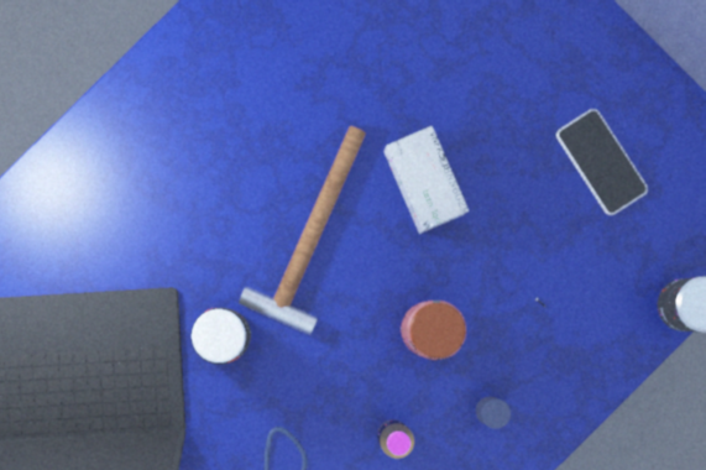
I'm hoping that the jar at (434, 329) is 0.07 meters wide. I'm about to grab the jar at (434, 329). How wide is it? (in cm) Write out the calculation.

Distance from the camera ≈ 178.1 cm
Edge pixels: (402, 330), (465, 330)
Size in the image = 465 - 402 = 63 px
Focal length ≈ 1350 px
Actual size = distance from the camera × size in the image / focal length = 178.1 × 63 / 1350 = 8.3 cm
